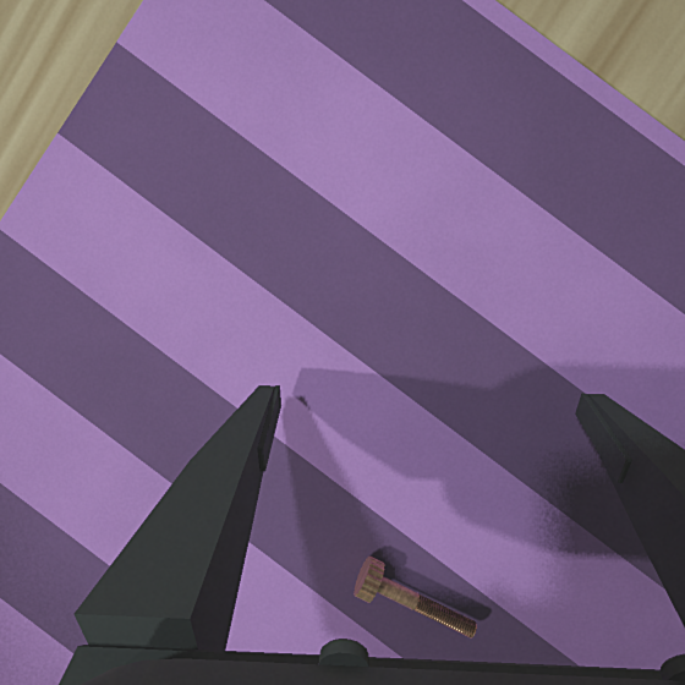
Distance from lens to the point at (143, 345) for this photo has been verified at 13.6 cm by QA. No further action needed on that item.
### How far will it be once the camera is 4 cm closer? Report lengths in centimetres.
9.6 cm

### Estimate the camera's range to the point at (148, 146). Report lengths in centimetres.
13.2 cm

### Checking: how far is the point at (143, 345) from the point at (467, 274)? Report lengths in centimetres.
9.3 cm

